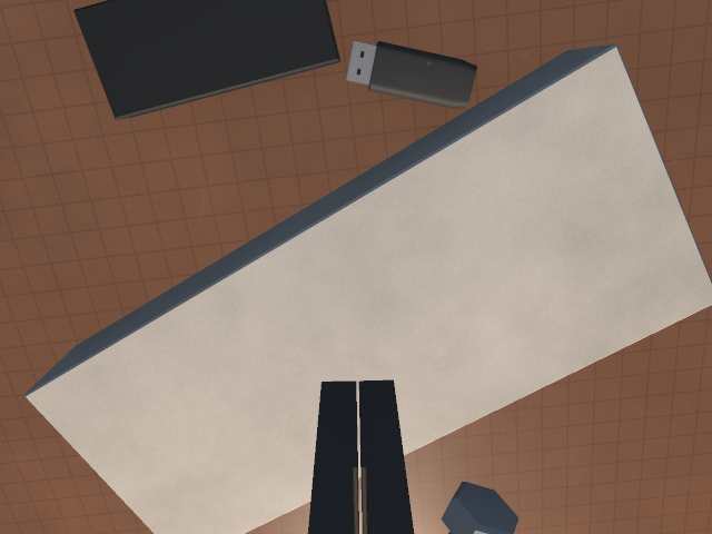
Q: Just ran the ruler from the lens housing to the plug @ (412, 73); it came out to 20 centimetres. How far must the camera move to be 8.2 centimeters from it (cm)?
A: 11.8
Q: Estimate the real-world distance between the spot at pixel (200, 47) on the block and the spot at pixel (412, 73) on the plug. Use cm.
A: 7.7
